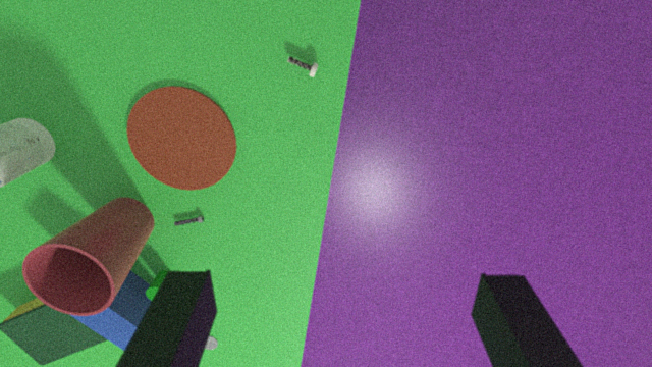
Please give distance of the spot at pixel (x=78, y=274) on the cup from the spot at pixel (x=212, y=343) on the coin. 18.3 cm
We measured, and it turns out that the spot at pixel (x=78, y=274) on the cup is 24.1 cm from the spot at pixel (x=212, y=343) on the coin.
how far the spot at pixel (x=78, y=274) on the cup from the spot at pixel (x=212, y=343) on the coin 24.1 cm
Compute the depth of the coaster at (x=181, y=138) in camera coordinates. 46.1 cm
